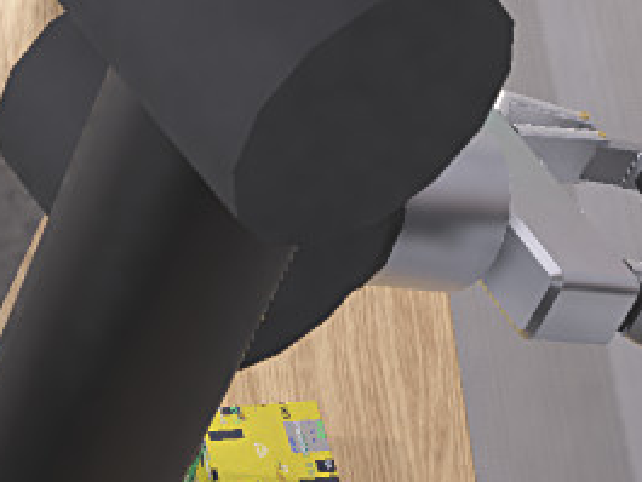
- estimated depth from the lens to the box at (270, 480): 130.8 centimetres
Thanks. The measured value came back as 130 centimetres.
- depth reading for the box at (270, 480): 130 centimetres
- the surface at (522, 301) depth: 90.3 centimetres
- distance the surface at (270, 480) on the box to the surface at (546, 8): 57.9 centimetres
